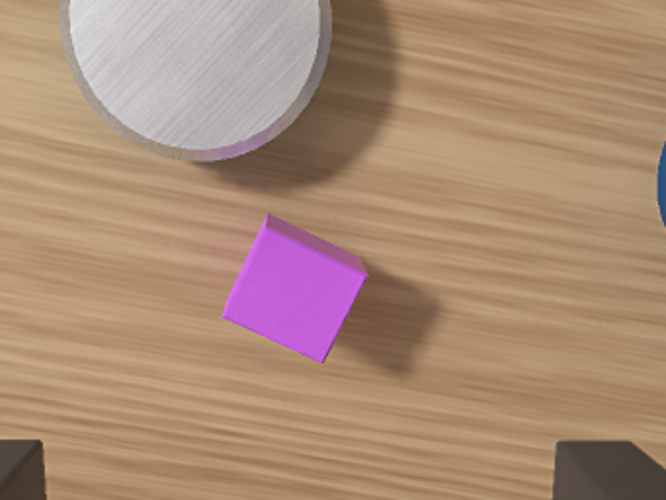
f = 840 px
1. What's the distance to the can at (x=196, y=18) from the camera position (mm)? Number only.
264
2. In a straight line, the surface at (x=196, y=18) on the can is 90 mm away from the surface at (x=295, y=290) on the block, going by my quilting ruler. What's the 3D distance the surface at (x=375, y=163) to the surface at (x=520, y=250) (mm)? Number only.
64
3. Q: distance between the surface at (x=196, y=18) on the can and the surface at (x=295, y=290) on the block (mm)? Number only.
90
